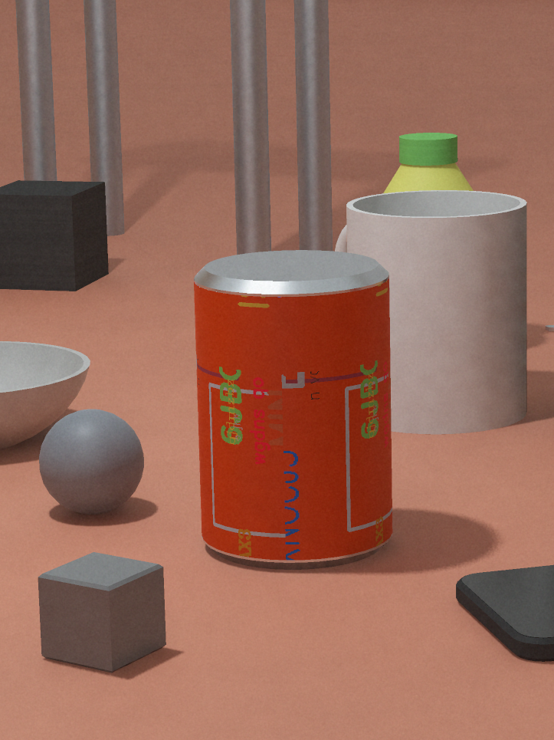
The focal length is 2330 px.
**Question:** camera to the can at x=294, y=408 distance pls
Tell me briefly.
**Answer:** Close to 85.8 cm.

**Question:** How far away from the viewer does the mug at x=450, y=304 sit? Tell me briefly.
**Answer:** About 105.6 cm from the camera.

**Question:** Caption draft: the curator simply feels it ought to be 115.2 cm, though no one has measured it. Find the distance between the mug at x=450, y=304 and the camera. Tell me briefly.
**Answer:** Somewhere near 105.6 cm.

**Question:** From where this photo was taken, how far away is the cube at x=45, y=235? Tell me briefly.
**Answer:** Around 142.9 cm.

